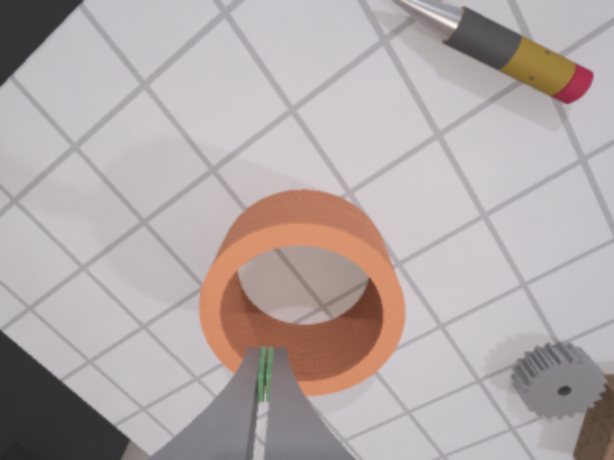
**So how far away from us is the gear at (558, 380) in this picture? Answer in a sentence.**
The z-distance from the camera to the gear at (558, 380) is 23.7 cm.

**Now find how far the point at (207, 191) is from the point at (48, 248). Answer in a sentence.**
The Euclidean distance from the point at (48, 248) to the point at (207, 191) measures 10.3 cm.

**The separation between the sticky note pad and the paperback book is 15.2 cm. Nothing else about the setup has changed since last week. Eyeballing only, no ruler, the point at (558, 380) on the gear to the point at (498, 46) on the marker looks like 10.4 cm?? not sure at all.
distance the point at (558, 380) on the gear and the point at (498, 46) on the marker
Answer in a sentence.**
Measured point to point, the point at (558, 380) on the gear and the point at (498, 46) on the marker are 18.8 cm apart.

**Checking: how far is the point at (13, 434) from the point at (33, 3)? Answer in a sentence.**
A straight line from the point at (13, 434) to the point at (33, 3) would be 155.3 cm long.

